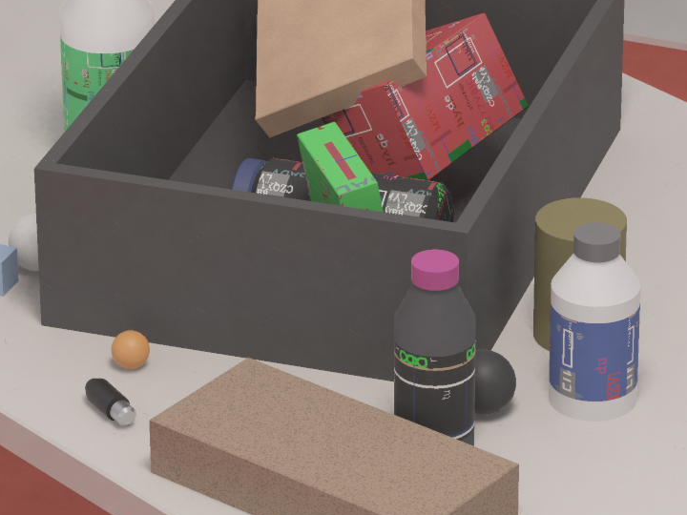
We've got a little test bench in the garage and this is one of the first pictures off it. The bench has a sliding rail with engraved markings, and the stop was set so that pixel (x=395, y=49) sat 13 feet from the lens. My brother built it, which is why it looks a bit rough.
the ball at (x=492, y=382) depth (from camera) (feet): 12.2
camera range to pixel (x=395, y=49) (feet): 13
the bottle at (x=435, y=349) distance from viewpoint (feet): 11.9
